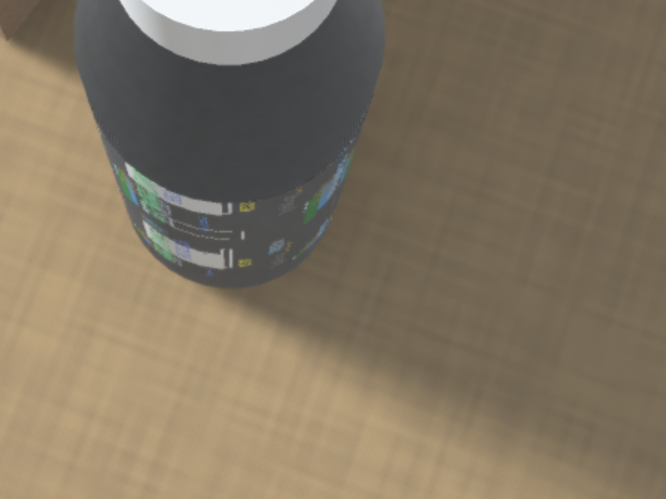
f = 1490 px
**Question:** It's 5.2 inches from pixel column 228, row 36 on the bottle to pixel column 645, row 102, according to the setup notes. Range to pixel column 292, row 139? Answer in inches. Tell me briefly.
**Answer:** The camera is 6.2 inches from pixel column 292, row 139.

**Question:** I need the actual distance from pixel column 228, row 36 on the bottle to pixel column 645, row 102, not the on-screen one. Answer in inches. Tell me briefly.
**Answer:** It comes to 5.2 inches.

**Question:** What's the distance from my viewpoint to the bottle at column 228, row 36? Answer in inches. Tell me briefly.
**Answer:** That's 5.2 inches.

